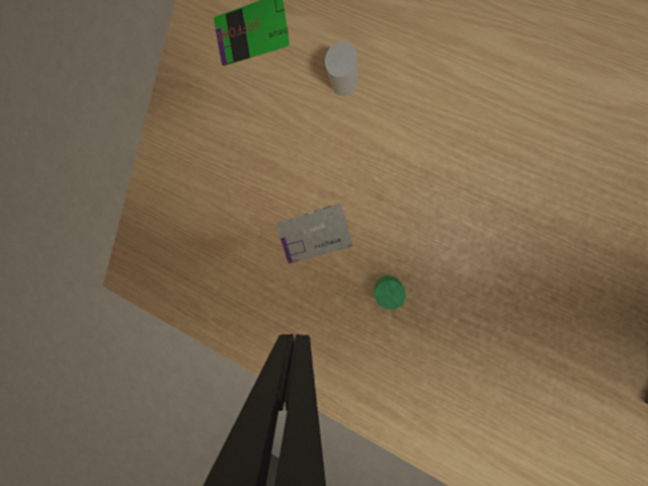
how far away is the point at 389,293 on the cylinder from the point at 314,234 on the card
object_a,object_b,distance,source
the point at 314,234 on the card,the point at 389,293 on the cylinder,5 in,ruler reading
5 in
